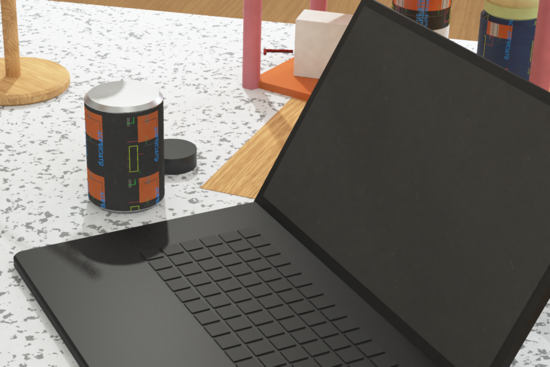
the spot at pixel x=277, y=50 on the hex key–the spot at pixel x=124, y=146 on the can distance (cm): 49.1
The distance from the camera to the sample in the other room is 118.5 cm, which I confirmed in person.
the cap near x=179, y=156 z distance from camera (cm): 123.4
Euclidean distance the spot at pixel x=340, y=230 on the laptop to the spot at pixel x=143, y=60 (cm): 56.5
